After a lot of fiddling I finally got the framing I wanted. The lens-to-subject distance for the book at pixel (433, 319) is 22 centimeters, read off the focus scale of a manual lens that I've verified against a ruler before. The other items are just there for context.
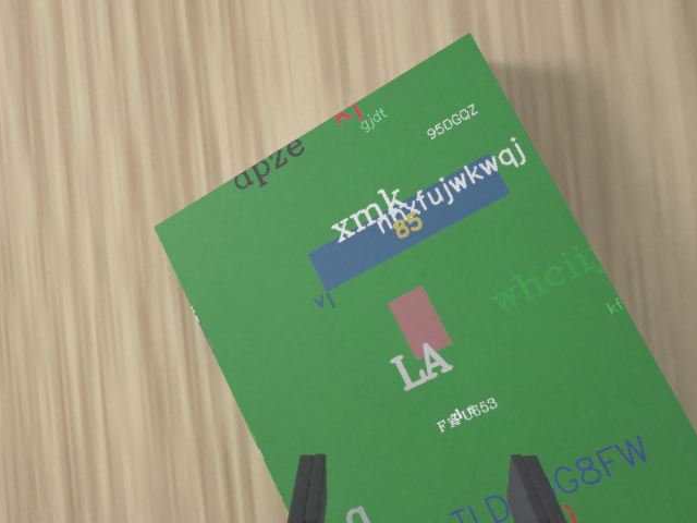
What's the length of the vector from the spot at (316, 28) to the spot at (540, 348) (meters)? Straight line: 0.175 meters.
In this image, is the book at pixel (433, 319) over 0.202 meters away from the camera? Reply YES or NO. YES
